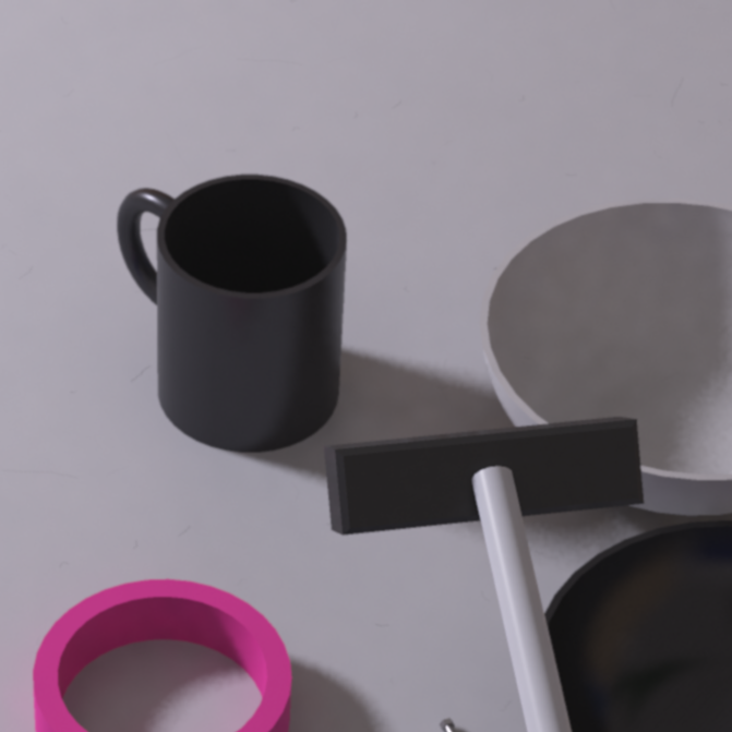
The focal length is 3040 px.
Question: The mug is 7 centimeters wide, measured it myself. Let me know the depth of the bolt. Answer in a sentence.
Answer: In camera coordinates, the bolt has a depth of 106 centimeters.

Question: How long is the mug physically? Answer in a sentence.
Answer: Along its longest axis, the mug measures 10 centimeters.

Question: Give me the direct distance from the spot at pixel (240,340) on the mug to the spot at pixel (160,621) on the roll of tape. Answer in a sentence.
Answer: A string stretched from the spot at pixel (240,340) on the mug to the spot at pixel (160,621) on the roll of tape would measure 11 centimeters.

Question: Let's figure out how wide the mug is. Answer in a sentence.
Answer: The width of the mug is 7 centimeters.

